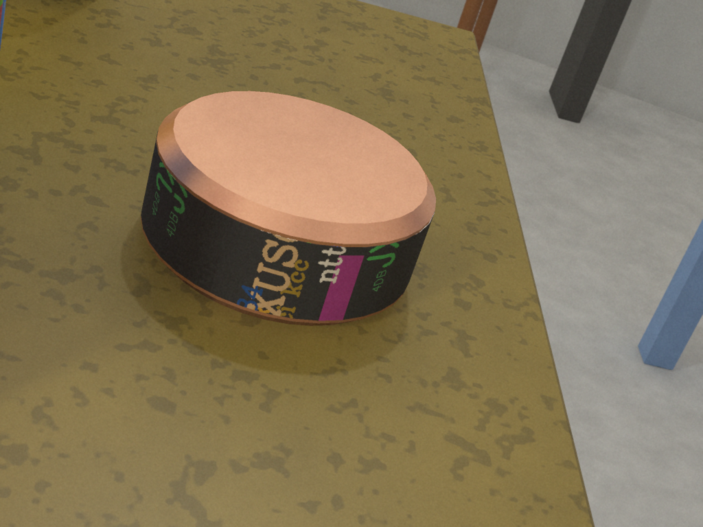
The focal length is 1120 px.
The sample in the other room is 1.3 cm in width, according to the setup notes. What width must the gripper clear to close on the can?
8.1 cm
